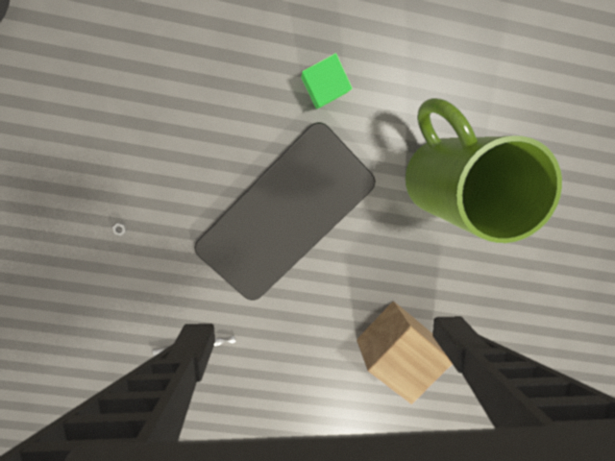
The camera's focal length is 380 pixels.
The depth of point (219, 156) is 32 cm.
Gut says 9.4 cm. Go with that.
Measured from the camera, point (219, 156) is 32 cm away.
